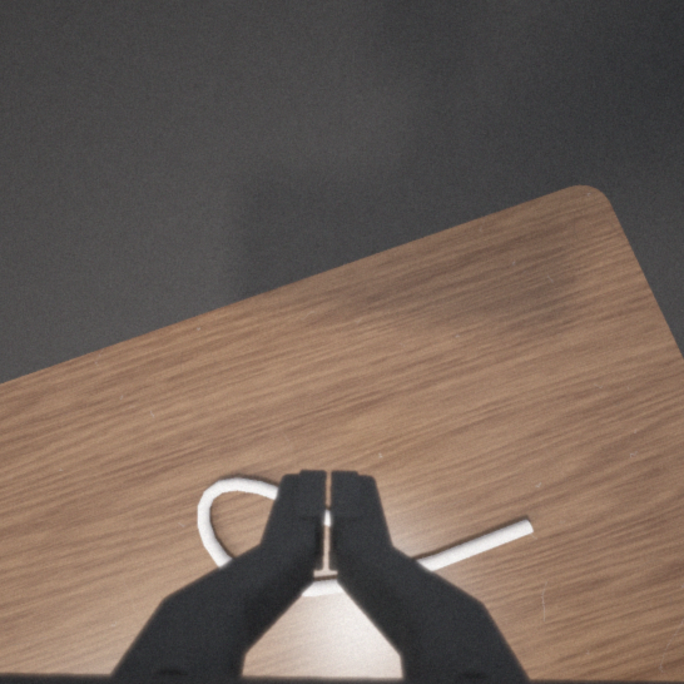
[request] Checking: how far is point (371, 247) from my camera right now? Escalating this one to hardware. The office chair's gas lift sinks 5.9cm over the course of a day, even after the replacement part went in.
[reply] 27.9cm
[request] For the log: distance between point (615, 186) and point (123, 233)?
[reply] 30.6cm
